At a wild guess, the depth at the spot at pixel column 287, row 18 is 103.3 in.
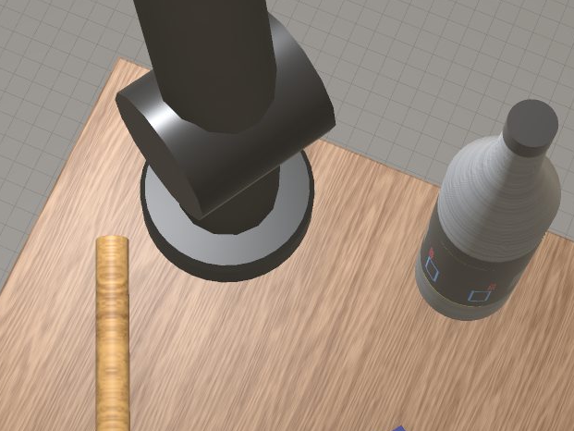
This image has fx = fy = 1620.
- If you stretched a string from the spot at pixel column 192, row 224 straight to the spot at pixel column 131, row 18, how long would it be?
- Approx. 34.9 in
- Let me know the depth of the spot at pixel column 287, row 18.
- Approx. 80.5 in
